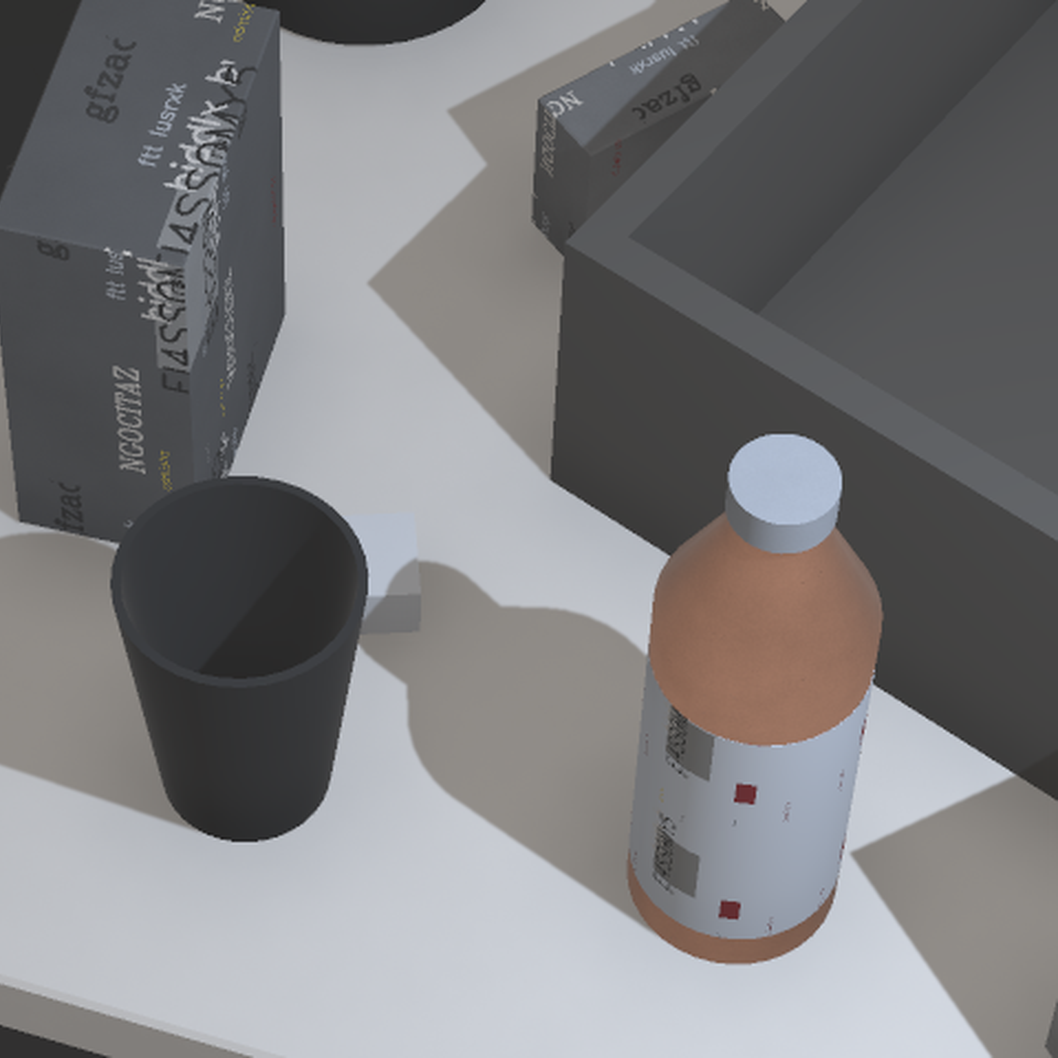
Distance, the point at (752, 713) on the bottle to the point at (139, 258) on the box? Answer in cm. Measured in 3D, the distance from the point at (752, 713) on the bottle to the point at (139, 258) on the box is 22.7 centimeters.
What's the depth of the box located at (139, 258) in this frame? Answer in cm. The distance between the lens and the box located at (139, 258) is 126.4 centimeters.
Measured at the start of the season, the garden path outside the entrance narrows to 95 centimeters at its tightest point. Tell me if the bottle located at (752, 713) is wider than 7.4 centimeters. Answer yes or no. No
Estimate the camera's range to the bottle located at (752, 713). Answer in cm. The z-distance from the camera to the bottle located at (752, 713) is 118.7 centimeters.
